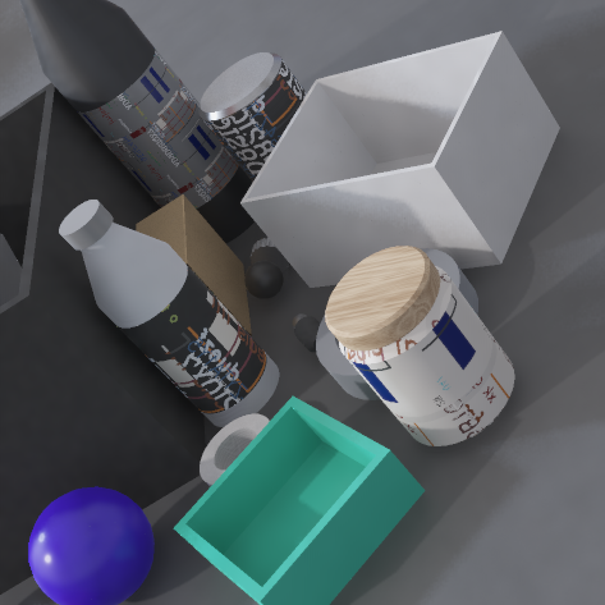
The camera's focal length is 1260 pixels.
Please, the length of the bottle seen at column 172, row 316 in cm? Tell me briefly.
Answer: Roughly 17.4 cm at its longest.
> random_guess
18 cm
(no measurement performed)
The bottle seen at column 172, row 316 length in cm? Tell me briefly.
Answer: Probably 17.4 cm.
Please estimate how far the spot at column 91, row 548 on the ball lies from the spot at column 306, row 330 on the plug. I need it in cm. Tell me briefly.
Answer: About 19.8 cm, straight-line.
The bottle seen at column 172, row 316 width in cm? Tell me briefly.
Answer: About 5.7 cm.
